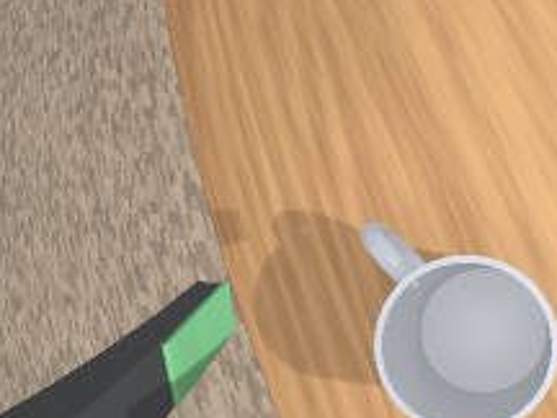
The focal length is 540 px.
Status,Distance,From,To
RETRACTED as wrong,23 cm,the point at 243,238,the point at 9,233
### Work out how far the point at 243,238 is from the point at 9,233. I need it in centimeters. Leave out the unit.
135.3

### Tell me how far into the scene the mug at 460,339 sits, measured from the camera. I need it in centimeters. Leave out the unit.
26.5

